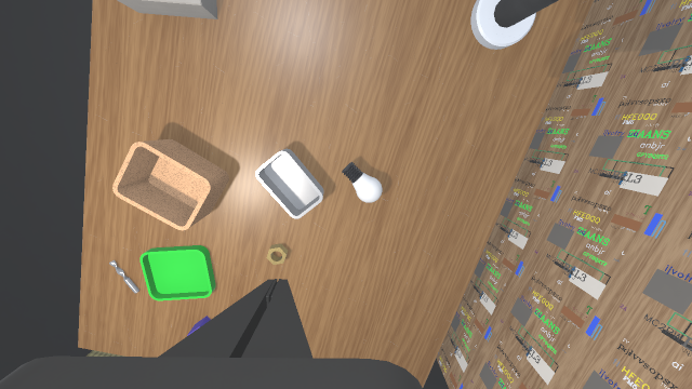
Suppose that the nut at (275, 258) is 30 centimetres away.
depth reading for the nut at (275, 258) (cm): 30
